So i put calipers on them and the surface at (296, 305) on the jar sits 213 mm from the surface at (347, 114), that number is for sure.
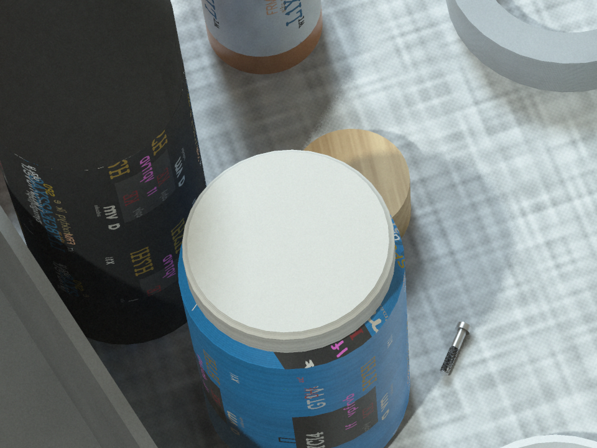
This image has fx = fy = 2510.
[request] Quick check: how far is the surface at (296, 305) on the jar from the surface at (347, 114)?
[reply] 213 mm
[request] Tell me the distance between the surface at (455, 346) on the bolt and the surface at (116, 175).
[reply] 191 mm
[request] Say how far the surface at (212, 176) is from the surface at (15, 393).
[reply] 132 mm
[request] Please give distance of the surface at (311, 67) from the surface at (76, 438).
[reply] 205 mm
